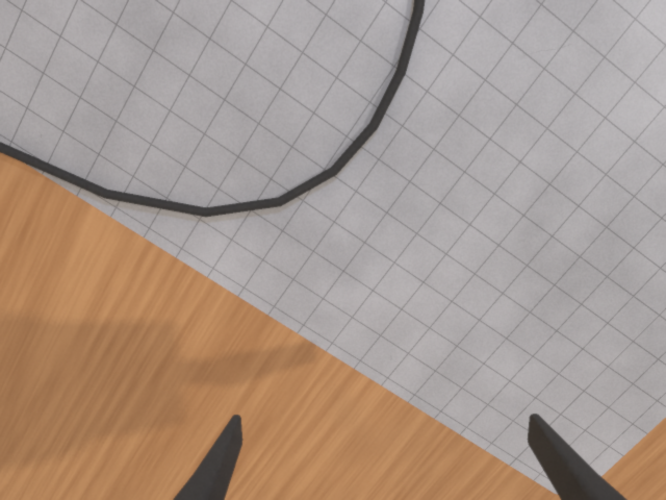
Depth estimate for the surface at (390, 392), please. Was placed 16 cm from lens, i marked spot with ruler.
It's 16 cm.
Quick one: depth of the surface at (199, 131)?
13.5 cm.
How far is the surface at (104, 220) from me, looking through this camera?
The depth is 14.4 cm.
